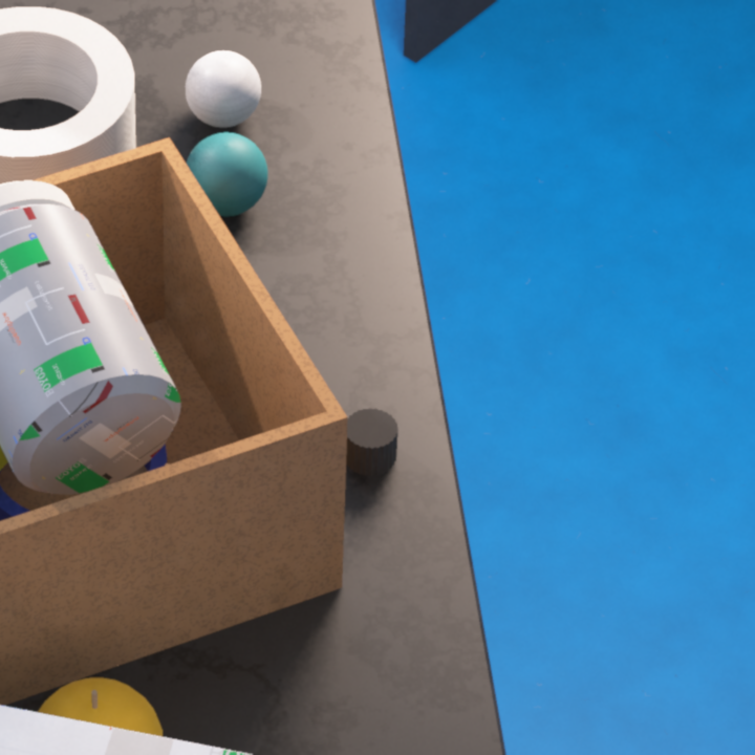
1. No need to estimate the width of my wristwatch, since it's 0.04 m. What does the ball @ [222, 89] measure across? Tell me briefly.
My estimate is 0.04 m.
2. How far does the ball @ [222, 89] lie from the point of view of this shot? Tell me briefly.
The depth is 2.08 m.
